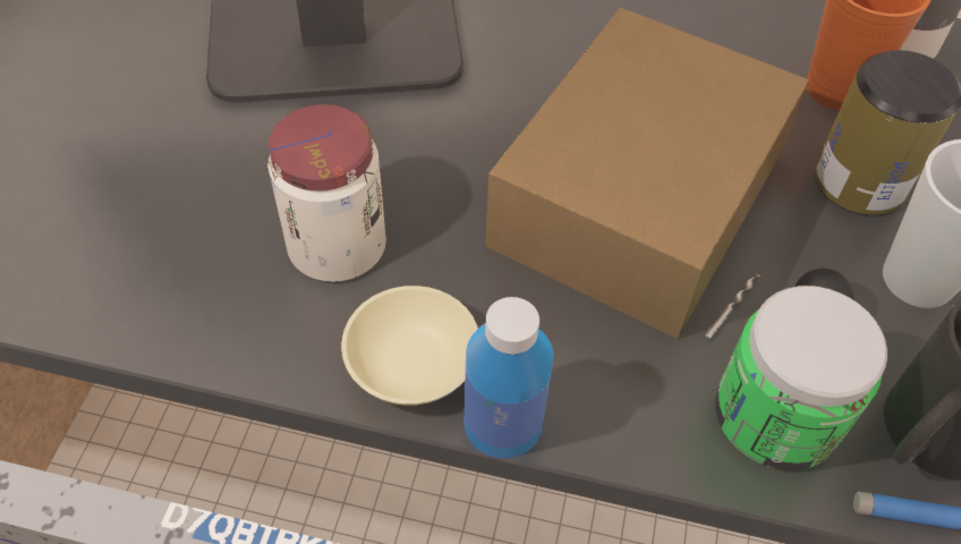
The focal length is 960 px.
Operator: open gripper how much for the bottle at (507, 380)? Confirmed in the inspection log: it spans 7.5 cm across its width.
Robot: The stated value is 7.5 cm.
